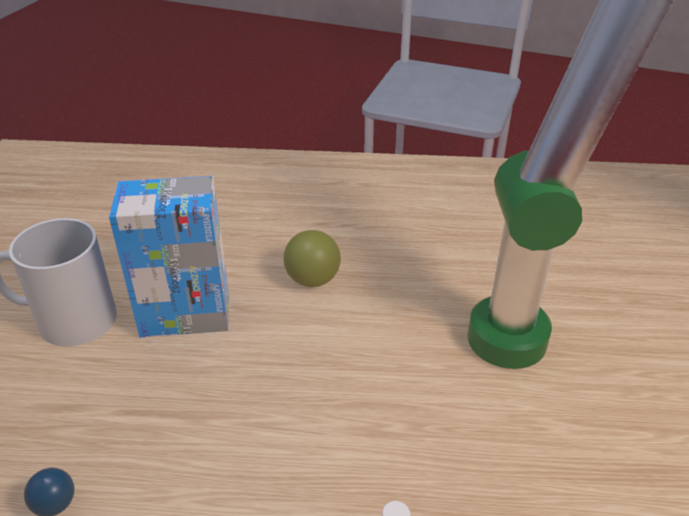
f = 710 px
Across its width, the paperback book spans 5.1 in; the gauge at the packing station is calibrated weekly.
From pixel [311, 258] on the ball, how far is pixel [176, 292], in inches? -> 6
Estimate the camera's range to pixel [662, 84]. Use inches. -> 133.3
